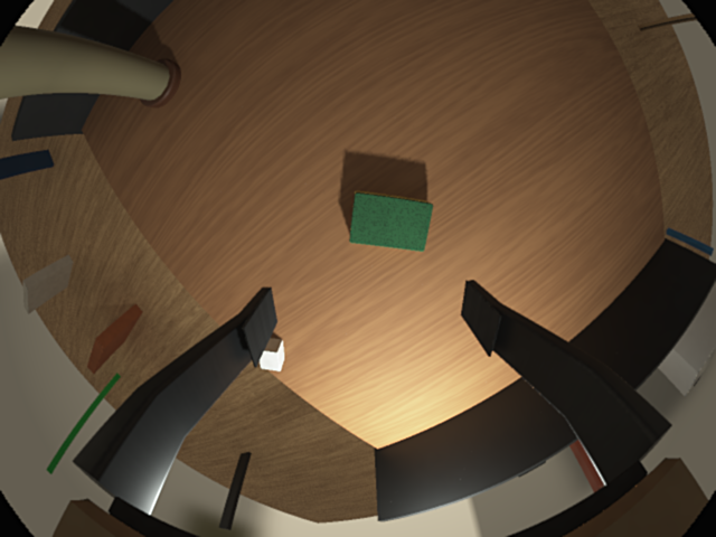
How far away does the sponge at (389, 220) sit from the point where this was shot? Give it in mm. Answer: 352 mm
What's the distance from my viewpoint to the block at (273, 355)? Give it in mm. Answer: 433 mm
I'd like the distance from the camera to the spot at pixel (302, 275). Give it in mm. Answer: 418 mm
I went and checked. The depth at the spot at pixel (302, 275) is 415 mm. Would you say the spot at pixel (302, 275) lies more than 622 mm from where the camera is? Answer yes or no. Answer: no
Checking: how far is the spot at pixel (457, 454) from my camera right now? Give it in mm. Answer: 470 mm
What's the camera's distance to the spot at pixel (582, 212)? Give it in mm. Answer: 368 mm
